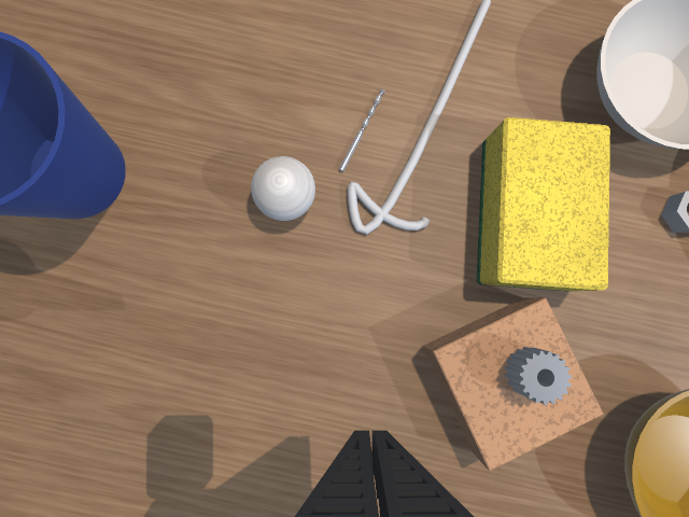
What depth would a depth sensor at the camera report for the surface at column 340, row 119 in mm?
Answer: approximately 291 mm
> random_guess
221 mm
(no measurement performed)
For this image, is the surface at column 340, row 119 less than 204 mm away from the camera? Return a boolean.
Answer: false
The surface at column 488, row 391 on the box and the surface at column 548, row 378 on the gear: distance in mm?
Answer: approximately 34 mm
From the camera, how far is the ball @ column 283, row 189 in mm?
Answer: approximately 246 mm
